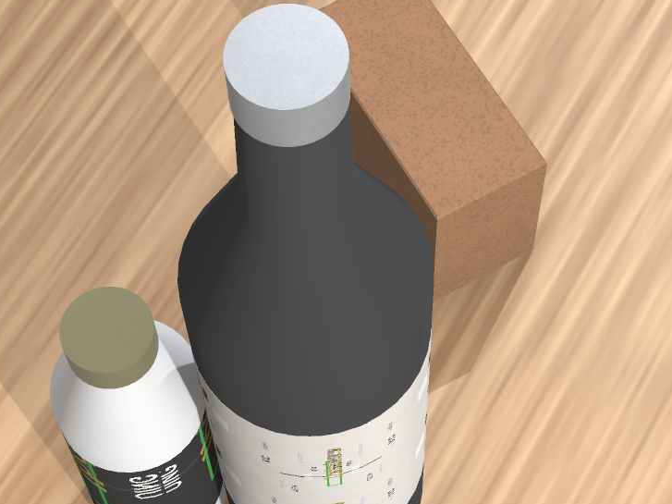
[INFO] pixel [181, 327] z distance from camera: 28.4 inches
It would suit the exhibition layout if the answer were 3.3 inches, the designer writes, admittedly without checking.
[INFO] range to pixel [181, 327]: 28.4 inches
